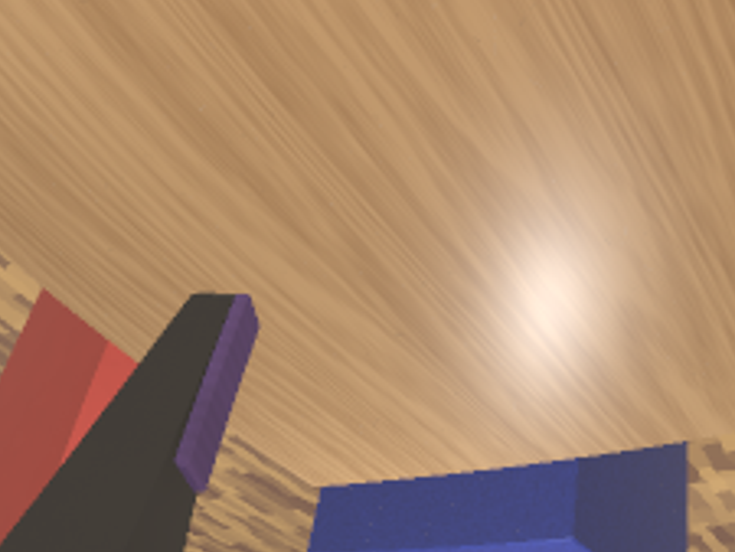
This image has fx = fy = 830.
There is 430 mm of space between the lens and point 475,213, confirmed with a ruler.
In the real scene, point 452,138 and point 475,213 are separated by 53 mm, point to point.
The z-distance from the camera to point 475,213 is 430 mm.
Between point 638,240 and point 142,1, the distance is 276 mm.
